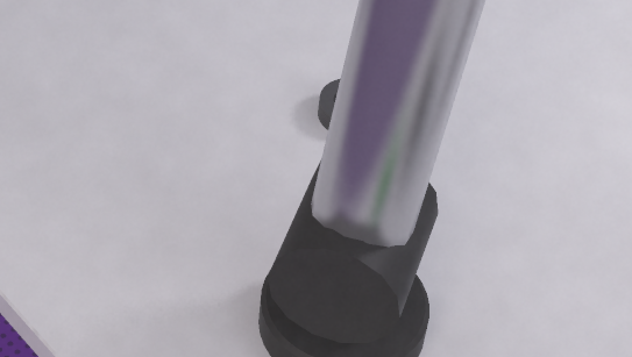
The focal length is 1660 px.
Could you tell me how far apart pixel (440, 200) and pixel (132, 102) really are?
0.289 meters
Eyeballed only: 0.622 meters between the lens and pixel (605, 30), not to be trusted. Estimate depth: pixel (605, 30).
1.601 meters
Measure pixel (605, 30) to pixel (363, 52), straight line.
0.587 meters
